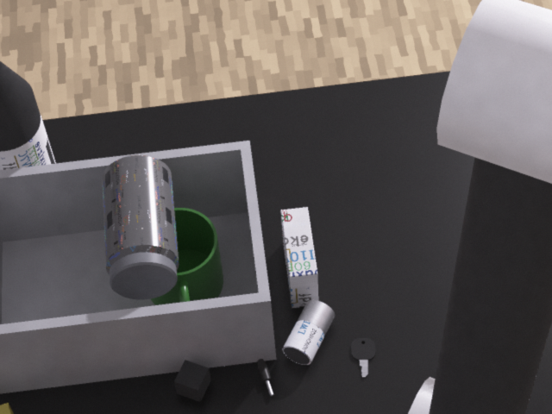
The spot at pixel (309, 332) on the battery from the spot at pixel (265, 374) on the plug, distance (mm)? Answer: About 63mm apart.
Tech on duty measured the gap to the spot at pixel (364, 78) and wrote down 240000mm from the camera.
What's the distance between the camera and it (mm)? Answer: Roughly 2725mm. The 240000mm figure must have the wrong number or unit.
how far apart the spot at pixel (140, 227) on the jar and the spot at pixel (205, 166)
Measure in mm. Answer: The distance is about 142mm.
